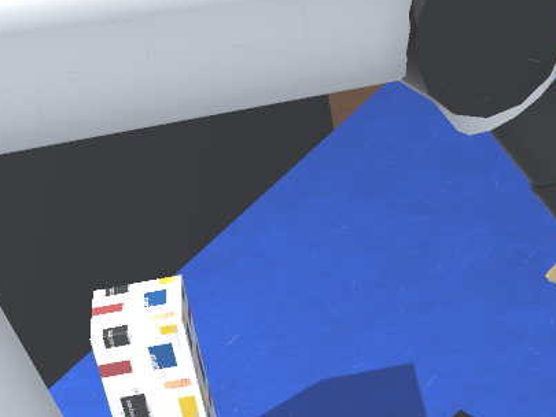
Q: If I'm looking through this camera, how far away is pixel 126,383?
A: 1091 millimeters.
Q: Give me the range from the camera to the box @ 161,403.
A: 1102 millimeters.
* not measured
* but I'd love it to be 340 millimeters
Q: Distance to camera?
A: 1102 millimeters.
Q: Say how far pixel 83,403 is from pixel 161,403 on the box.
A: 247 millimeters.
